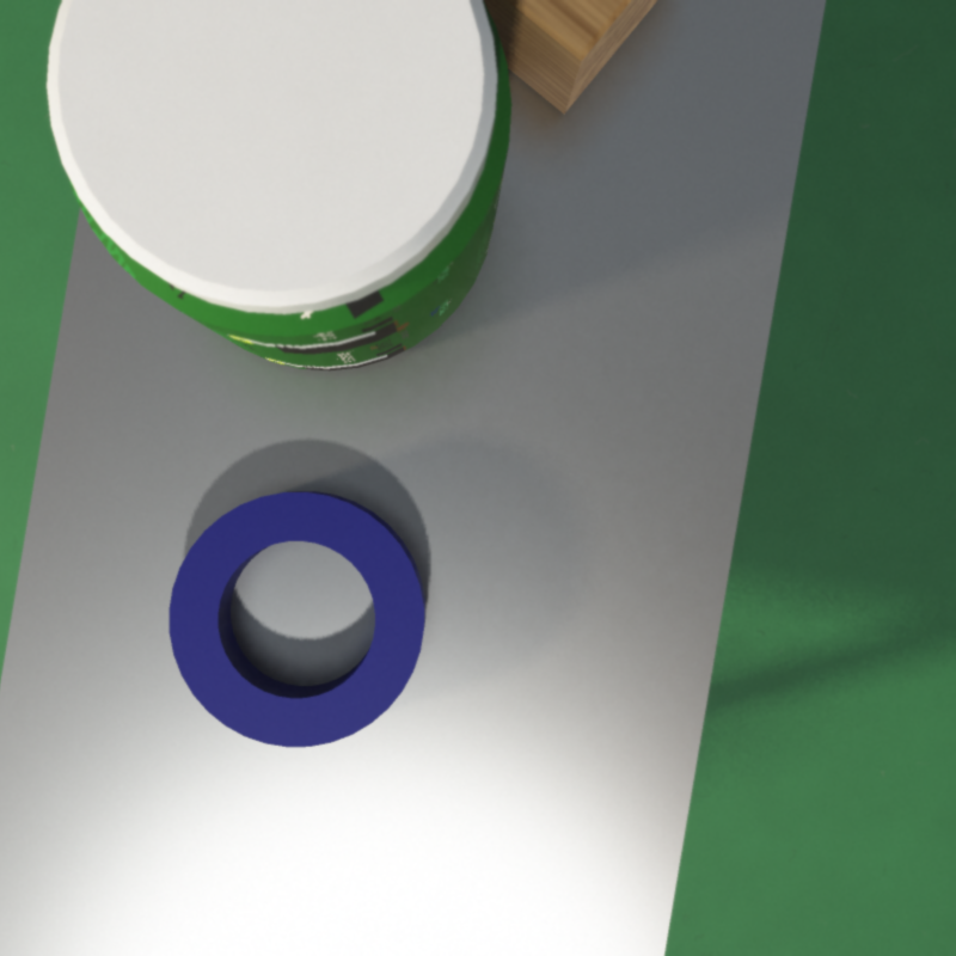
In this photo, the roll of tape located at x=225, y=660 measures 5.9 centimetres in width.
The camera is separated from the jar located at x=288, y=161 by 26.4 centimetres.
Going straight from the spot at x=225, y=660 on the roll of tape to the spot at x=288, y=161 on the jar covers 14.4 centimetres.
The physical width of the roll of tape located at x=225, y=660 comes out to 5.9 centimetres.
